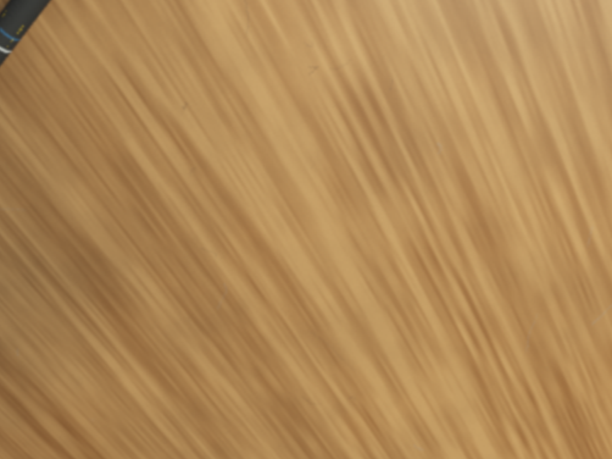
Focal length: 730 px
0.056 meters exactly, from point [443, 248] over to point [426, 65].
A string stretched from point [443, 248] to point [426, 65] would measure 0.056 meters.
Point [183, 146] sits 0.201 meters from the camera.
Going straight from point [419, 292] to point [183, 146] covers 0.085 meters.
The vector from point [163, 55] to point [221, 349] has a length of 0.097 meters.
